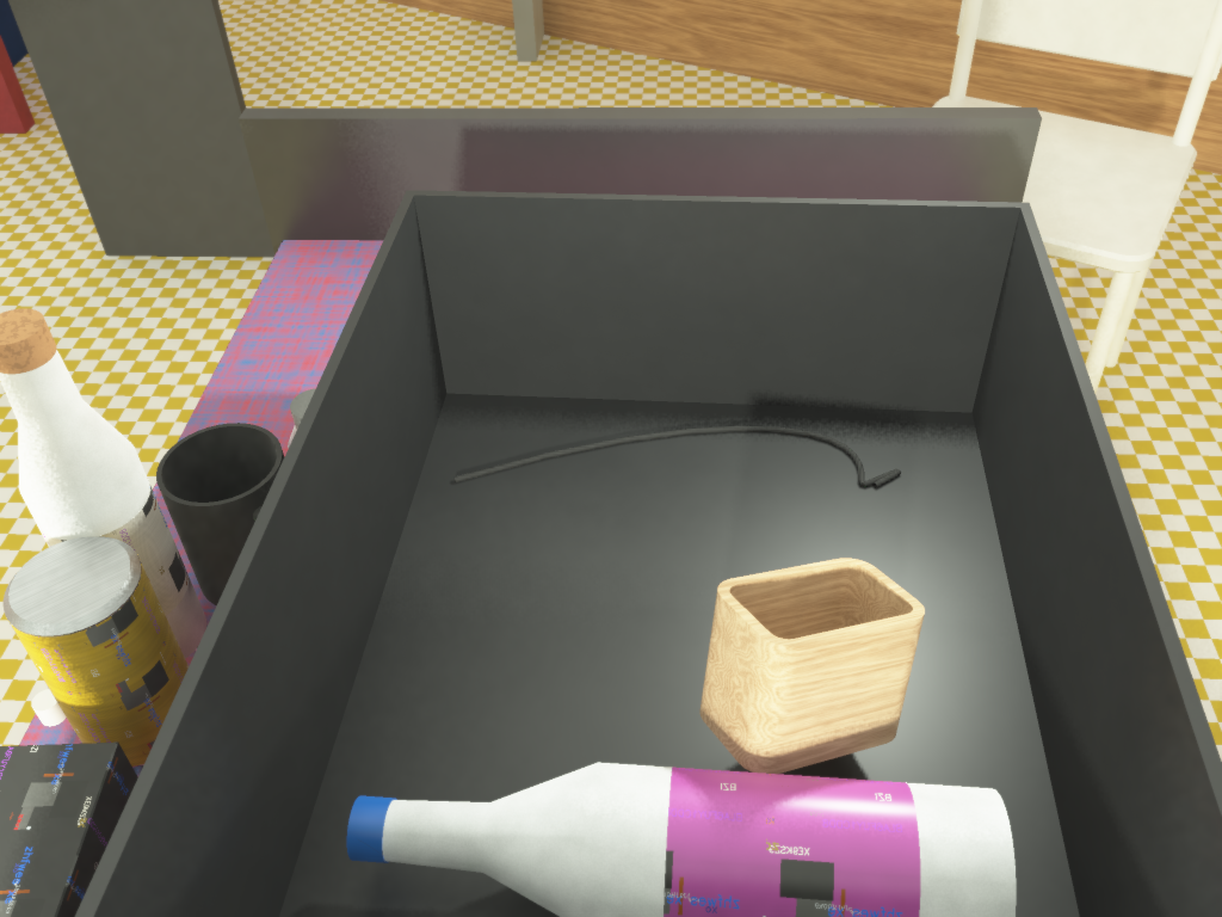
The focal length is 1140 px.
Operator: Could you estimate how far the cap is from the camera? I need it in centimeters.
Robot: 64 cm
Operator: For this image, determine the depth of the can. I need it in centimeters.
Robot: 55.8 cm
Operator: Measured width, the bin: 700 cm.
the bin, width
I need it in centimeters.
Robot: It looks closer to 9.9 cm, so I'd double-check that 700 cm.
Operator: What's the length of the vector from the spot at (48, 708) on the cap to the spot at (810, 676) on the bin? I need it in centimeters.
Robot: 42.6 cm
